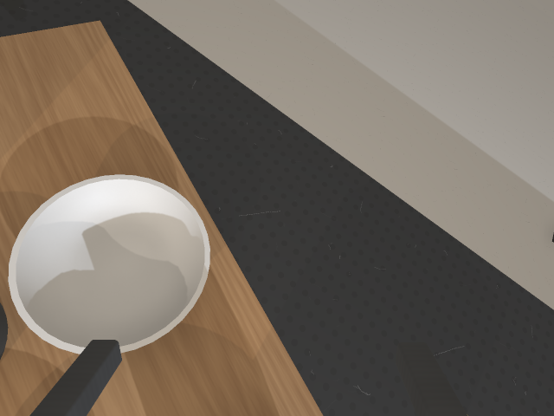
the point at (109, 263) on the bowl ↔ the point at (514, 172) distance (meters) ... 1.741
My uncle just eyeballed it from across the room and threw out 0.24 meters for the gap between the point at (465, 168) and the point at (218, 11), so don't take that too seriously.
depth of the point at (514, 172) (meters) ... 1.479
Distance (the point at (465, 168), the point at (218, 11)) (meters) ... 1.223
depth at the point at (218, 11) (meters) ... 1.375
